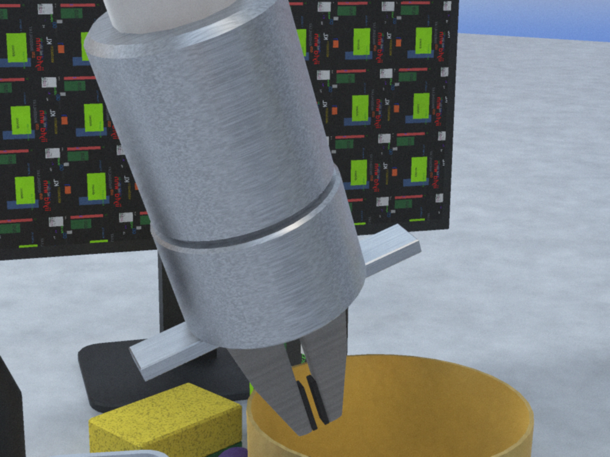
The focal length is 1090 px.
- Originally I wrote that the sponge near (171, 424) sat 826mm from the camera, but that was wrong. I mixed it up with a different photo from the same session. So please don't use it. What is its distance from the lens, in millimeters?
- Its depth is about 903mm.
